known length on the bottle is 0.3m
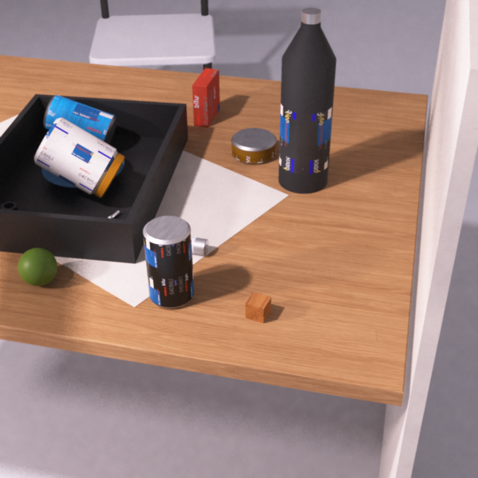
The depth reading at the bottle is 1.2m.
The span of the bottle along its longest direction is 0.3m.
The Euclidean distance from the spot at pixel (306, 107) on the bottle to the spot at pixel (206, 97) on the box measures 0.3m.
